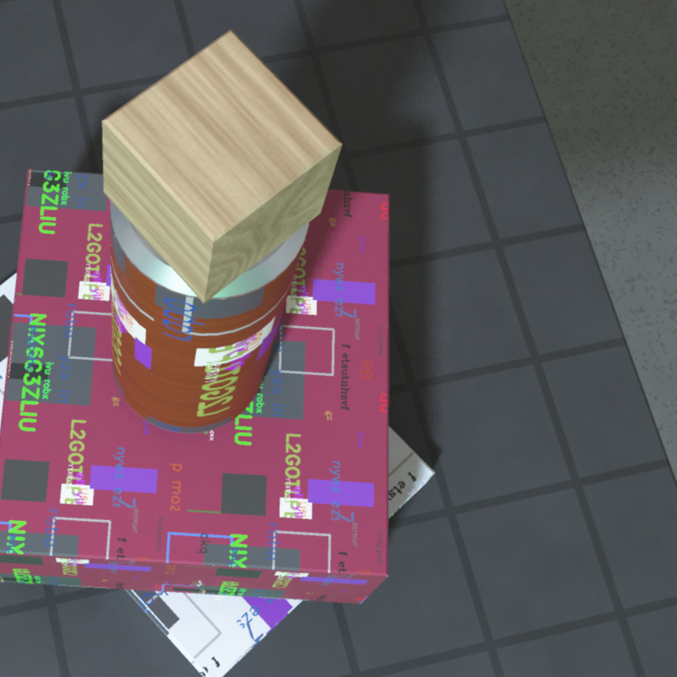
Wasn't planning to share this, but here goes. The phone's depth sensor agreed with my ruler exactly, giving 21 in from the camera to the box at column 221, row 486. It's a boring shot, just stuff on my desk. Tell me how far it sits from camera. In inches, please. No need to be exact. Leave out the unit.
21
